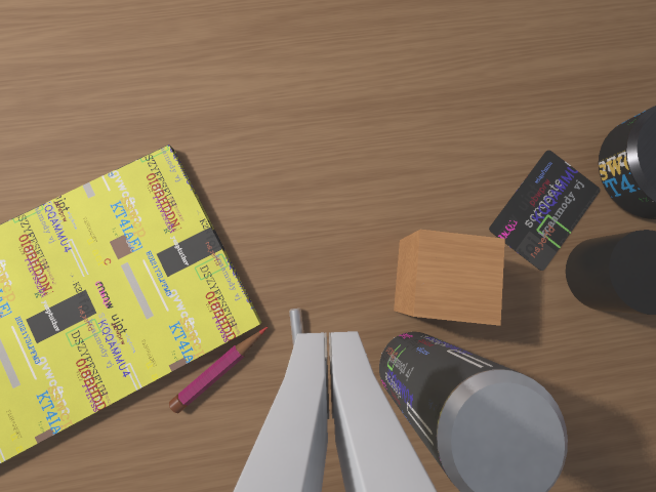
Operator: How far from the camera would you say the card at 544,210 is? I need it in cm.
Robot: The depth is 29.1 cm.
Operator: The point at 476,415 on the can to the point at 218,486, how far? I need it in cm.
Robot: Around 20.8 cm, point to point.
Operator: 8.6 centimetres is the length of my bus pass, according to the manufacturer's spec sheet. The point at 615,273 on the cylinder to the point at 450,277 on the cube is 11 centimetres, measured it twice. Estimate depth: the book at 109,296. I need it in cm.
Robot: The depth is 24.1 cm.
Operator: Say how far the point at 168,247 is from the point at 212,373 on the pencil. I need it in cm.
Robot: Straight line: 8.9 cm.
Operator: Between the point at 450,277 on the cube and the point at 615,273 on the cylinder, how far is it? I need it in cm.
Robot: It comes to 11 cm.
